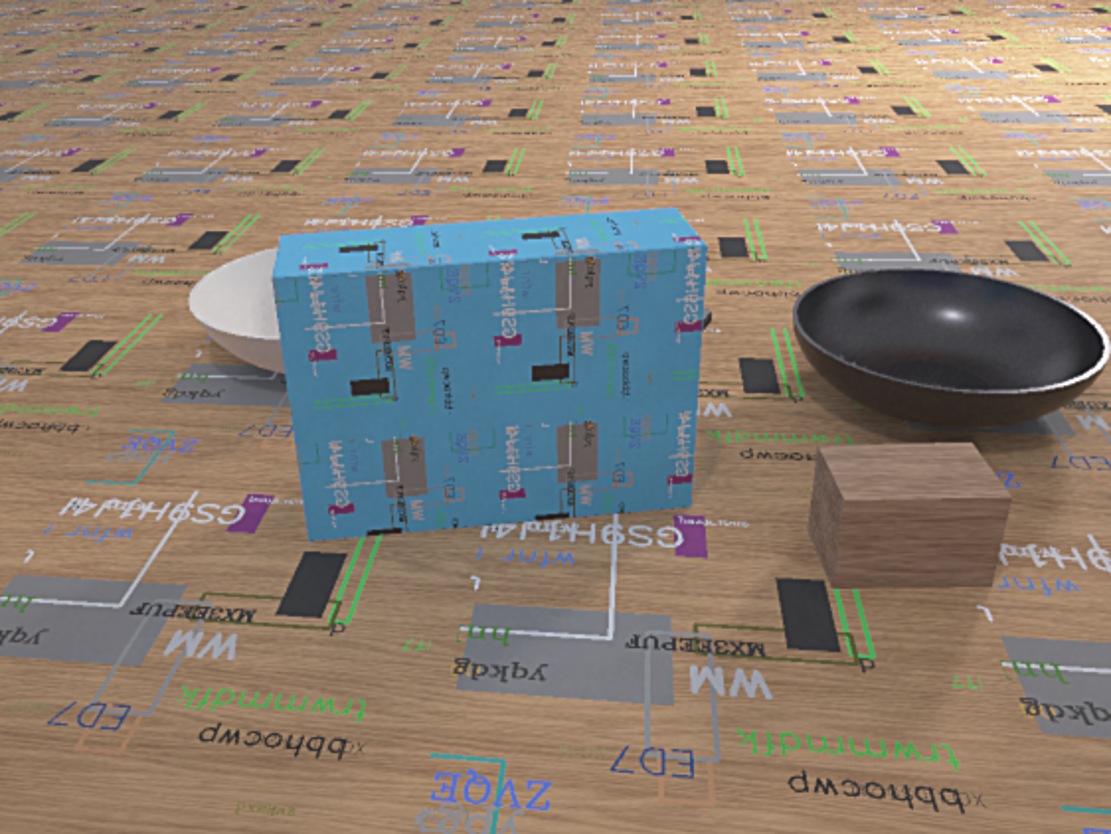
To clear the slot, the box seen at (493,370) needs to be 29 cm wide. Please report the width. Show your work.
Distance ≈ 55.3 cm
Edges: (287, 389), (701, 351)
Span in pixels = √((701 - 287)² + (389 - 351)²) = 416 px
Focal length ≈ 1050 px
Physical span = distance · span in pixels / focal length = 55.3 · 416 / 1050 = 21.9 cm
